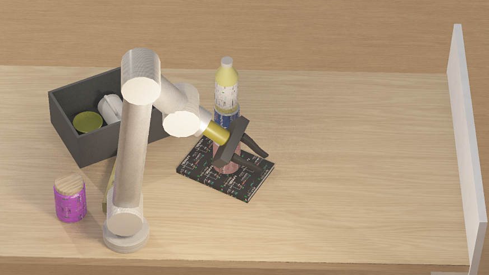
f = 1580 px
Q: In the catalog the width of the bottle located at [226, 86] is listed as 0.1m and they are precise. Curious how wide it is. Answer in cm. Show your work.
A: Real size ≈ 10.0 cm (your figure)
So the width is 10.0 cm.
